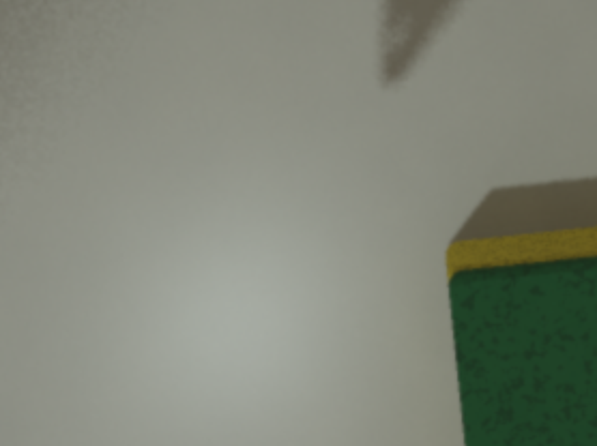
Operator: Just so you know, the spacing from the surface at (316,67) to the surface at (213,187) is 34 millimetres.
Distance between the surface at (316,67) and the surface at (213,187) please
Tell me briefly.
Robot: Based on your figure, 34 millimetres.
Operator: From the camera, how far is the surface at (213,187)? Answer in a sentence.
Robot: It's 188 millimetres away.
